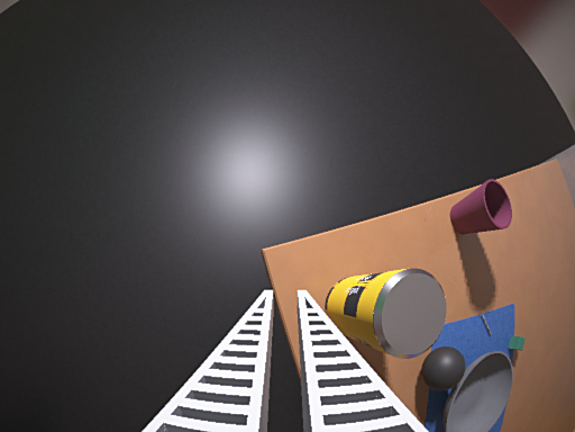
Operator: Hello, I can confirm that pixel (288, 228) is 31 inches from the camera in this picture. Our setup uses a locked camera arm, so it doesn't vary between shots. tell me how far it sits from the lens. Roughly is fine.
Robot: 31 inches
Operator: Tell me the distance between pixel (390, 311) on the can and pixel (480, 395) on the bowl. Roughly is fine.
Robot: about 11 inches
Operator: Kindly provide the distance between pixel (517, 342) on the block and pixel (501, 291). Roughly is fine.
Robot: about 3 inches
